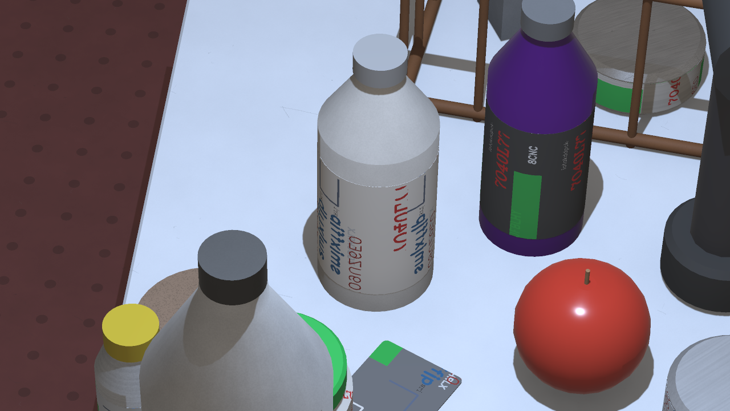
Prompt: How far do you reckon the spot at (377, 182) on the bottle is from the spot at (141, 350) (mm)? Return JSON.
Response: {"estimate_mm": 172}

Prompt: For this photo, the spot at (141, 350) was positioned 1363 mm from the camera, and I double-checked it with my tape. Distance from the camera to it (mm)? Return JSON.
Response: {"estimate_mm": 1363}

